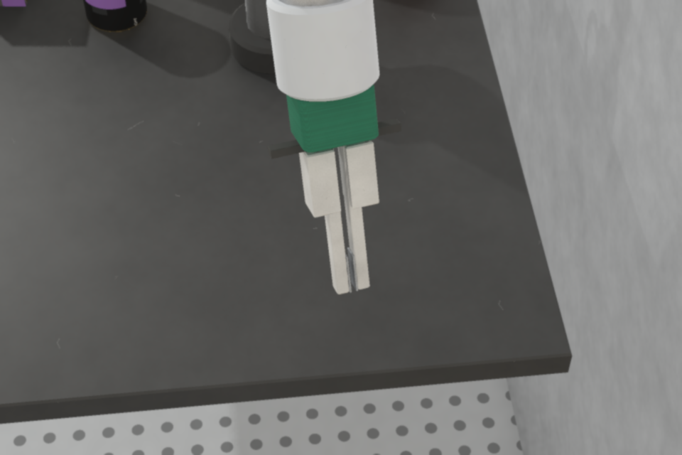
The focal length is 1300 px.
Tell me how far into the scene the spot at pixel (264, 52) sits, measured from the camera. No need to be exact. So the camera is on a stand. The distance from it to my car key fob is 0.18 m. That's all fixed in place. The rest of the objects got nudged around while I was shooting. about 1.33 m
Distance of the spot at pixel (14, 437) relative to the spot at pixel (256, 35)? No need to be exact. about 1.09 m
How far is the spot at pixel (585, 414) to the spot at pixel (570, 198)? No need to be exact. about 0.28 m
